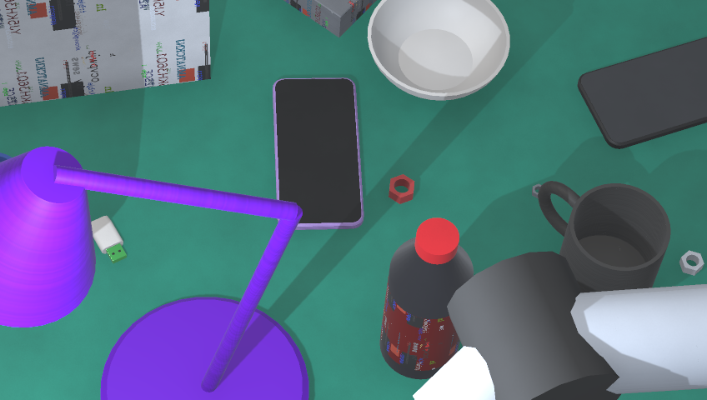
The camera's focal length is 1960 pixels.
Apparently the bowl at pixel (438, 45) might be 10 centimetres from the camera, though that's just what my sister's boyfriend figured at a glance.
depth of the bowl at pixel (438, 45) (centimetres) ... 163
